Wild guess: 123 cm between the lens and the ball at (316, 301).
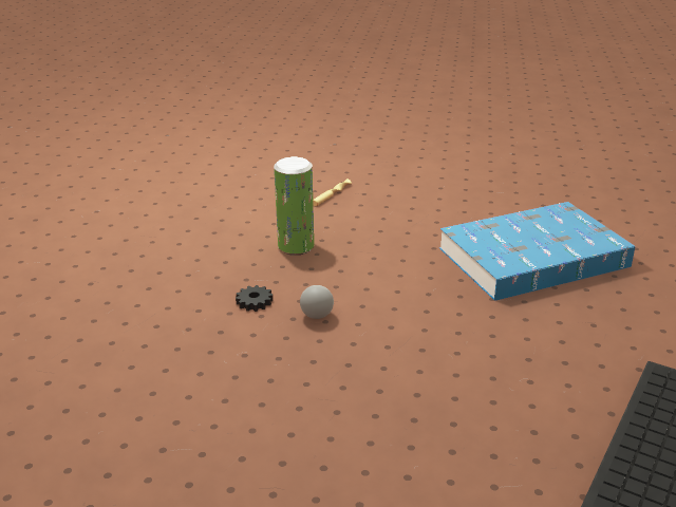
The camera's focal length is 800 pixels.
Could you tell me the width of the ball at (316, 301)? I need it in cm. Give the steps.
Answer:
Distance ≈ 99.6 cm
Edges: (300, 302), (333, 302)
Size in pixels = 333 − 300 = 33 px
Actual size = distance × size in pixels ÷ focal length = 99.6 × 33 ÷ 800 = 4.1 cm
